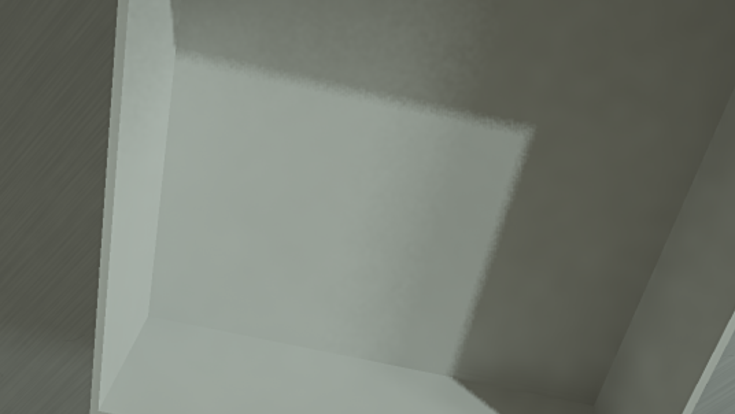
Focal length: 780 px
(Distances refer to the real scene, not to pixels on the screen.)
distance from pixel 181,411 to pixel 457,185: 15 cm
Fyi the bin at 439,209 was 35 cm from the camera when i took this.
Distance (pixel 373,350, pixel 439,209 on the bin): 8 cm
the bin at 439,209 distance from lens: 35 cm
